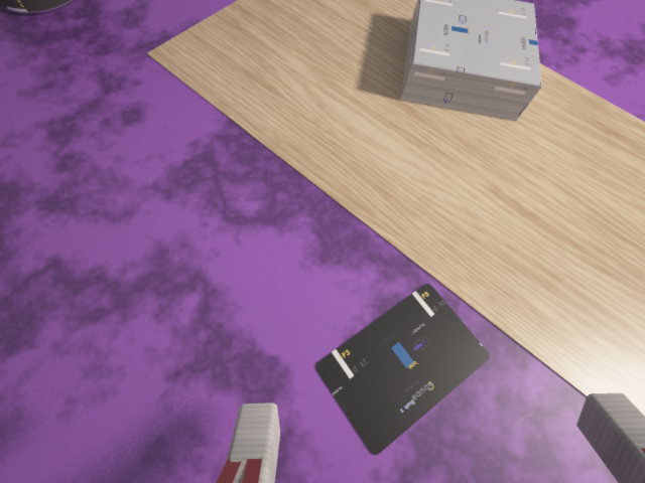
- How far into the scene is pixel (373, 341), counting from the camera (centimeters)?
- About 20.8 cm
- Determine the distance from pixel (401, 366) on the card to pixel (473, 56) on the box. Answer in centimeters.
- About 21.9 cm
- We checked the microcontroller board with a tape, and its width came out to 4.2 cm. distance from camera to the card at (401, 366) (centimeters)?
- About 20.3 cm
